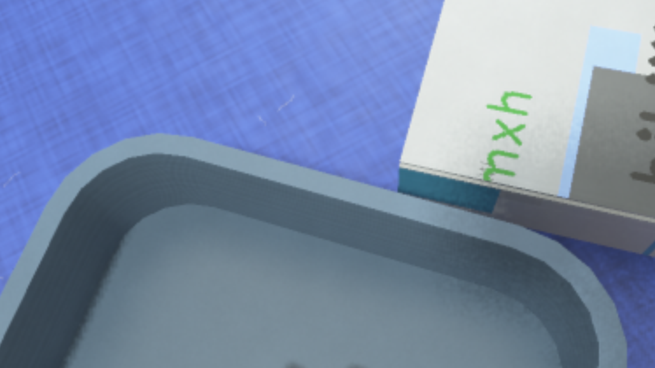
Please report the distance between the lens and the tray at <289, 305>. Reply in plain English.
Approximately 7.3 inches.
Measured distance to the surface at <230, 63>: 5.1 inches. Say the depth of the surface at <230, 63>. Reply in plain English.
The stated value is 5.1 inches.
